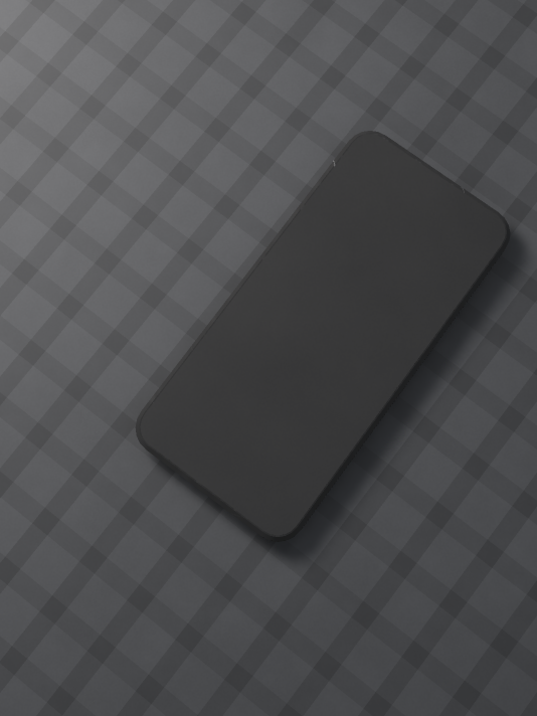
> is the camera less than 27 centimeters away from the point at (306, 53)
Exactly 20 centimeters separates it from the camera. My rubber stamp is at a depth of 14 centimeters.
Yep.
